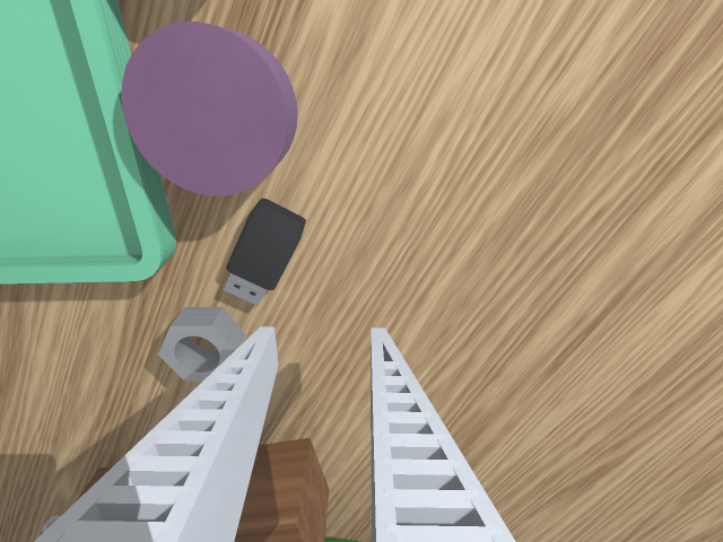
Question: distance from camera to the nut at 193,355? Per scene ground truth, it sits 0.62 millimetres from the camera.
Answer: I think there's been a mix-up: it looks like 164 millimetres, not 0.62 millimetres.

